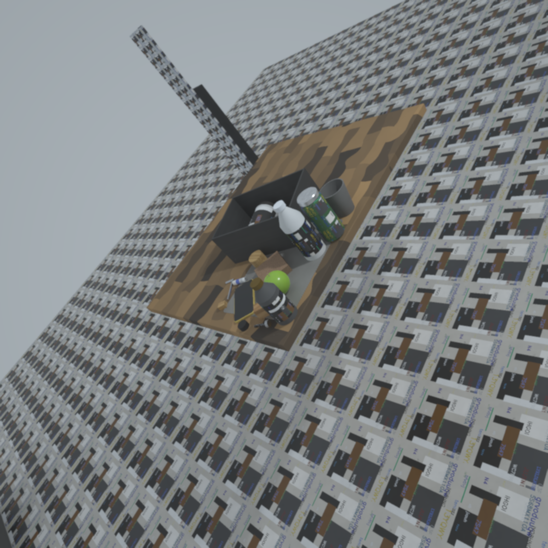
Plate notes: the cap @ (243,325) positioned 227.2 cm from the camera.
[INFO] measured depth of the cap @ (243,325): 227.2 cm
